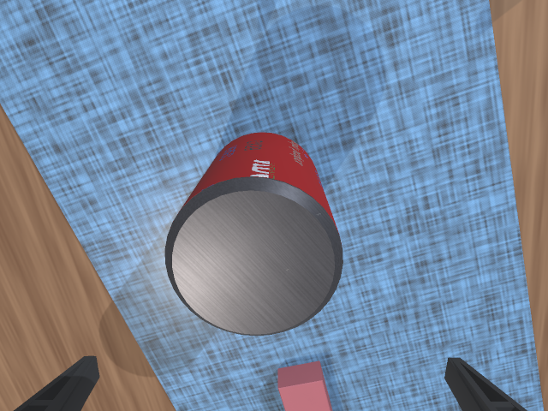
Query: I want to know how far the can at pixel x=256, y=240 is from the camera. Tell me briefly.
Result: Estimated at 151mm.
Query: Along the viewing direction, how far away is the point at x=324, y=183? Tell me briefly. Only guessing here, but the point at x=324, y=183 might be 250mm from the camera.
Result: Depth: 257mm.
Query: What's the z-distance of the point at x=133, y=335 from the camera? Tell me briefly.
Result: About 303mm from the camera.
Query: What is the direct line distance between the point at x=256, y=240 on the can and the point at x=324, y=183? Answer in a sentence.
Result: It comes to 117mm.
